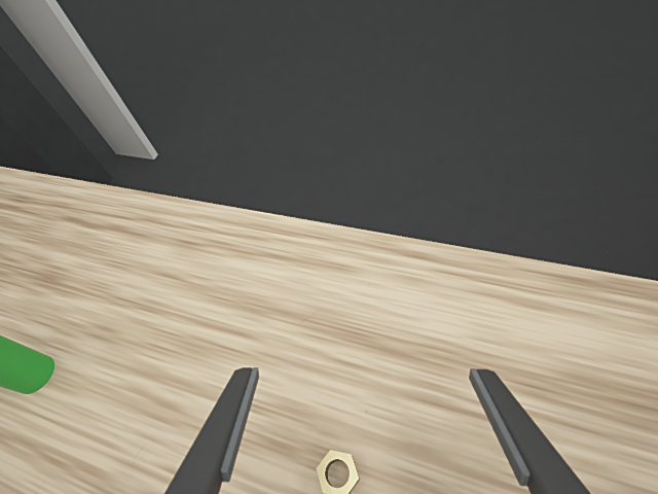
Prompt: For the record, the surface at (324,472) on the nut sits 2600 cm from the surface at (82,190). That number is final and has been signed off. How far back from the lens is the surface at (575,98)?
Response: 162.2 cm

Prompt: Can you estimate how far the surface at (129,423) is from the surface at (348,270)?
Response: 16.9 cm

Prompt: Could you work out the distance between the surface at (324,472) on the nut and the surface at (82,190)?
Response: 2600 cm can't be right. It looks like about 33.6 cm.

